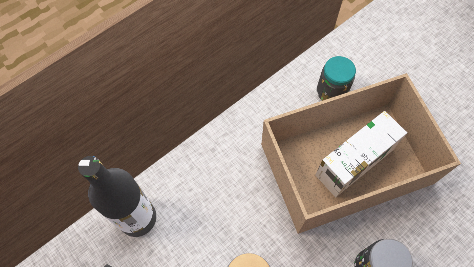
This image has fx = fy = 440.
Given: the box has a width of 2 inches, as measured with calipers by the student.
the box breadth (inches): 2
